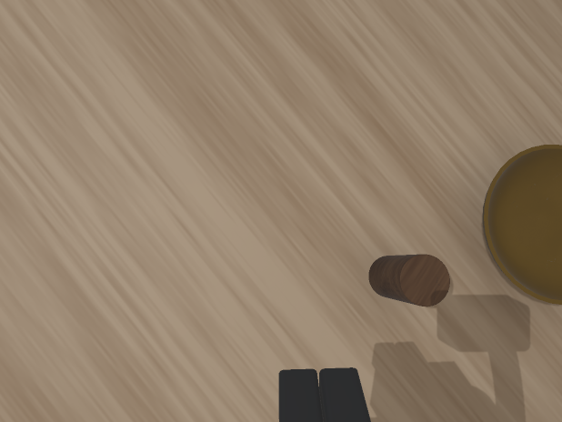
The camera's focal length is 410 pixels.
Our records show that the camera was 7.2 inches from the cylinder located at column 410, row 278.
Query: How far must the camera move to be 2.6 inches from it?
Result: 4.6 inches
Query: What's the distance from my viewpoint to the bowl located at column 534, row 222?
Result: 9.4 inches
